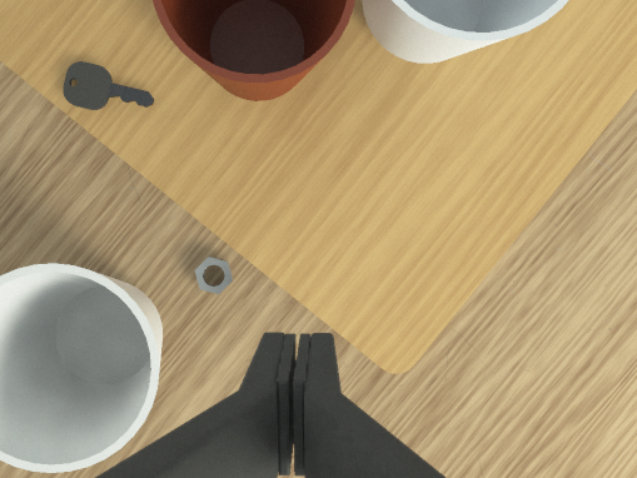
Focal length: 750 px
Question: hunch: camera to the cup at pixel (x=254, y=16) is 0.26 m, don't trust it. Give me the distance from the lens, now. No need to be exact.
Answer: It's roughly 0.36 m from the lens.

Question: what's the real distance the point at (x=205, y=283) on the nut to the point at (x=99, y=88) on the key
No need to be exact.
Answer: Roughly 0.1 m in a straight line.

